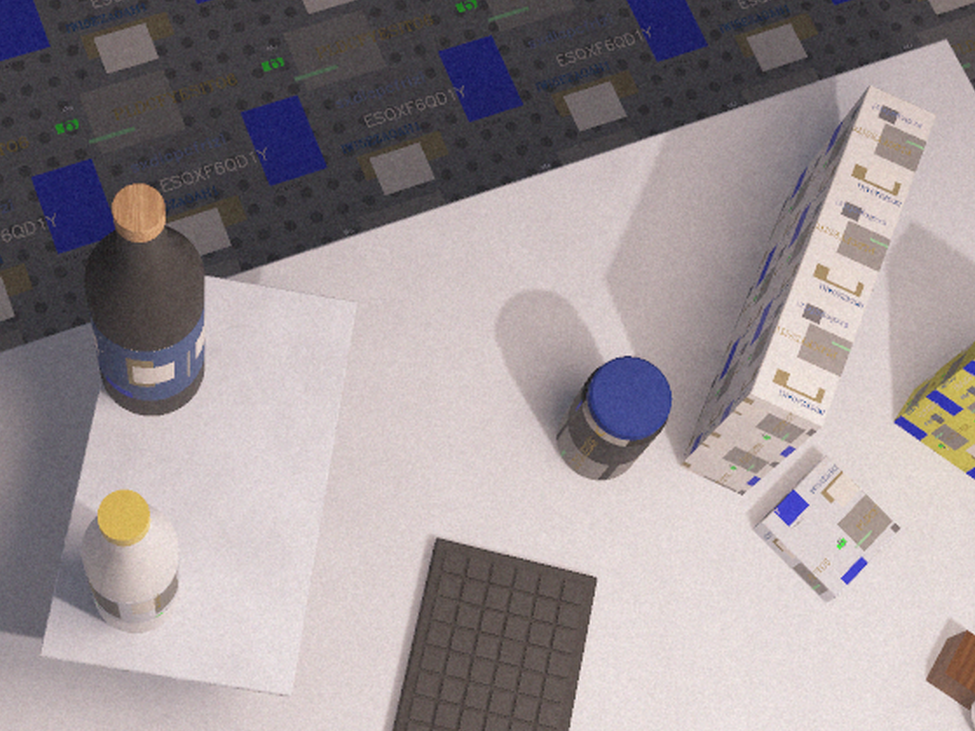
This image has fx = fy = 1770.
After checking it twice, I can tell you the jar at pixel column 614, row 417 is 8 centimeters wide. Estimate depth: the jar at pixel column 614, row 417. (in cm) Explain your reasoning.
True size ≈ 8.0 cm (your figure)
Edges: (577, 394), (650, 442)
Size in the image = √((650 - 577)² + (442 - 394)²) = 87 px
Depth = focal length × true size / size in the image = 1770 × 8.0 / 87 = 162.8 cm
